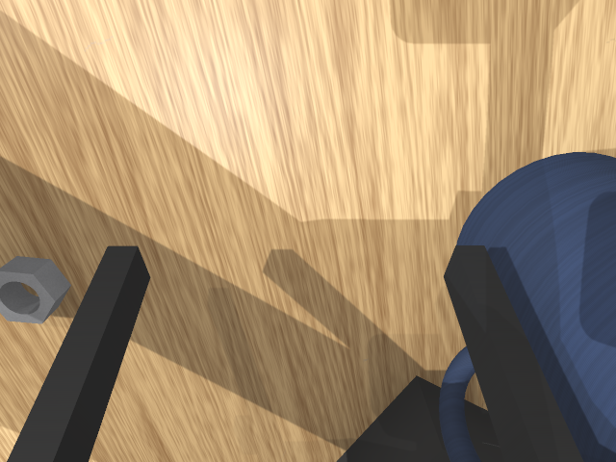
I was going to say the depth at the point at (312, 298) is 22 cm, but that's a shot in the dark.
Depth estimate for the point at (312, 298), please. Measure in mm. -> About 191 mm.
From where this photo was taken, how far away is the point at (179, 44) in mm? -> About 145 mm.
